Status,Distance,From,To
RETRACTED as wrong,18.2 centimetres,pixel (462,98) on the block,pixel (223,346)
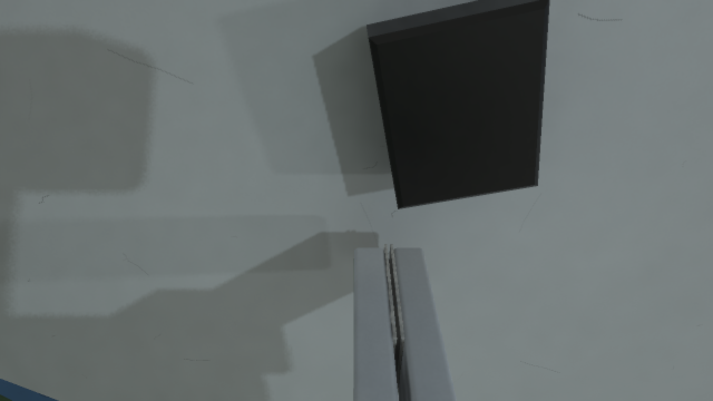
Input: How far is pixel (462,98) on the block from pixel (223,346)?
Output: Pixel (462,98) on the block and pixel (223,346) are 14 centimetres apart.
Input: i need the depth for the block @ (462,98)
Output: The depth of the block @ (462,98) is 8.2 centimetres.
